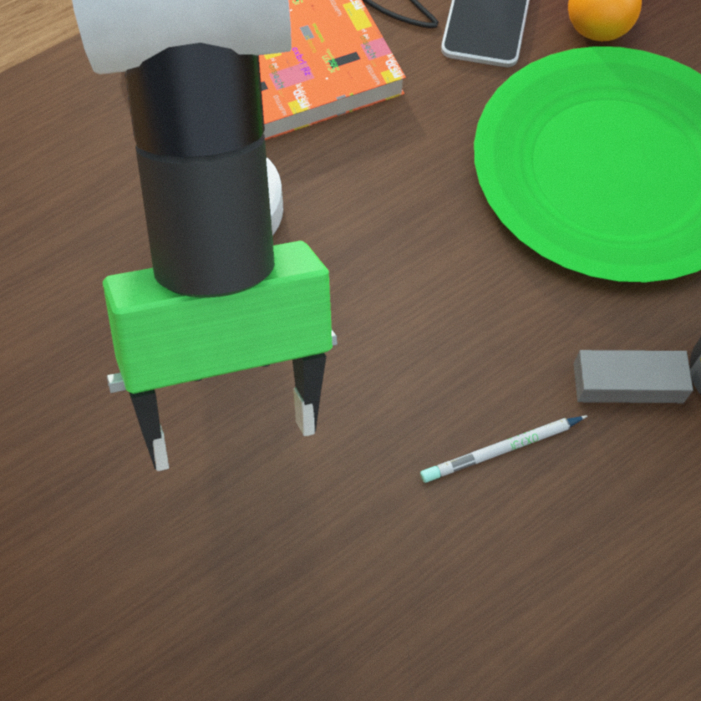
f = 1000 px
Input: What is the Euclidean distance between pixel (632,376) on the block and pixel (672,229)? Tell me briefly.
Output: 0.155 meters
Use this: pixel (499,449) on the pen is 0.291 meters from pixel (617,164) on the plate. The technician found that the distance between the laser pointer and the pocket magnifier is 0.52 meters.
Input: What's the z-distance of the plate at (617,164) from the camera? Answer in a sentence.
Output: That's 0.875 meters.
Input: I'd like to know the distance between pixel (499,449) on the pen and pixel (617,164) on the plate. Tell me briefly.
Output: Straight line: 0.291 meters.
